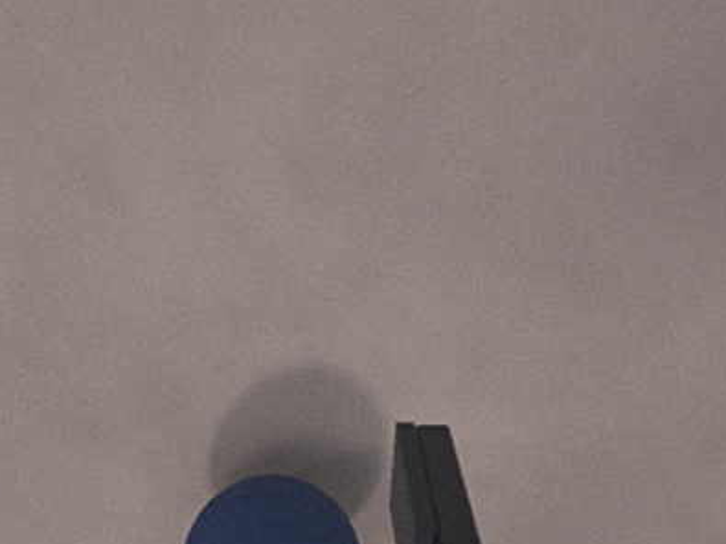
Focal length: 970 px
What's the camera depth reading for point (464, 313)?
about 22 cm

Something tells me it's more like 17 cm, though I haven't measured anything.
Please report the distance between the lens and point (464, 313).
about 22 cm

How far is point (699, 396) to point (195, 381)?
about 11 cm

